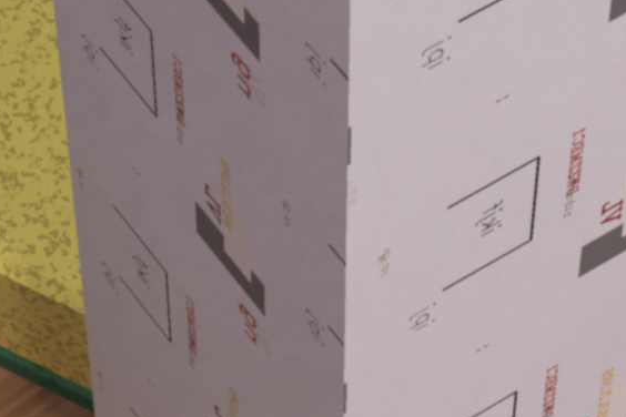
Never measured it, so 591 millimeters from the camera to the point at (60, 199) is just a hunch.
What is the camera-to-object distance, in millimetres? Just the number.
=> 528
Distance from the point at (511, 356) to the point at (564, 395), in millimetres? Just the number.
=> 21
